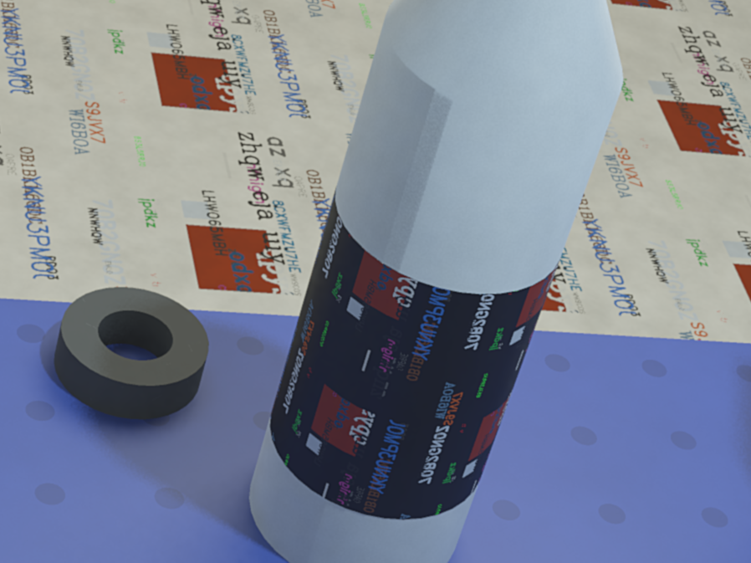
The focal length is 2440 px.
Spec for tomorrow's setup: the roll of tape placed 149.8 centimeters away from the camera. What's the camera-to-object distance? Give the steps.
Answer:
Actual size ≈ 6.1 cm
Edge pixels: (58, 335), (202, 371)
Apparent size = sqrt((202 - 58)^2 + (371 - 335)^2) = 148 px
Depth = focal length * actual size / apparent size = 2440 * 6.1 / 148 = 100.6 cm
